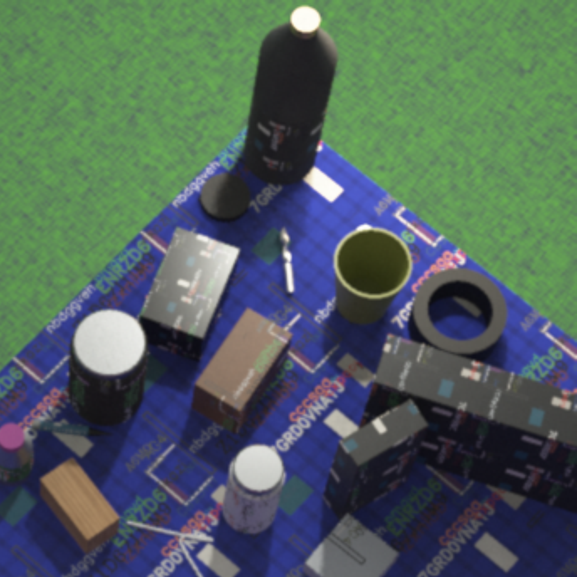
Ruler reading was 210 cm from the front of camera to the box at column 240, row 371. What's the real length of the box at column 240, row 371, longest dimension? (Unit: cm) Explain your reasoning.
Distance = 210.0 cm (as stated)
Endpoints: (209, 418), (273, 323)
Size in the image = √((273 - 209)² + (418 - 323)²) = 115 px
Focal length ≈ 2550 px
Real size = distance × size in the image / focal length = 210.0 × 115 / 2550 = 9.5 cm
